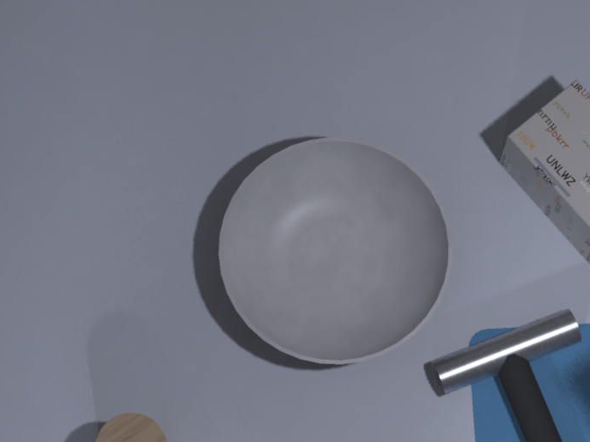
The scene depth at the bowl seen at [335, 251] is 1.53 m.
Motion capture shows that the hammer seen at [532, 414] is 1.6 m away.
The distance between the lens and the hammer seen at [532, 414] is 1.6 m.
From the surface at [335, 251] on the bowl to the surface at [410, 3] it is 0.23 m.
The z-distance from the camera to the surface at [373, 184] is 1.66 m.
